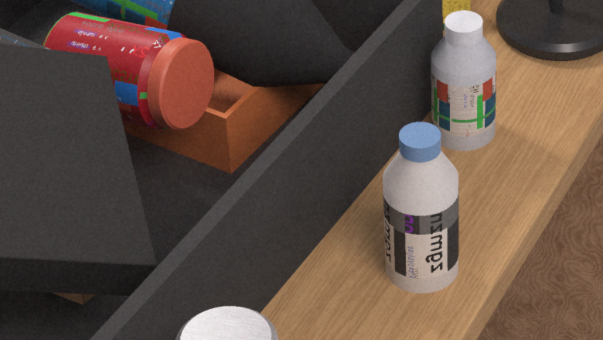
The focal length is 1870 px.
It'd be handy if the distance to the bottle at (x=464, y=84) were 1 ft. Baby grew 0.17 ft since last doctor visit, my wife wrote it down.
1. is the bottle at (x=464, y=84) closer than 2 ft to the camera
Nope
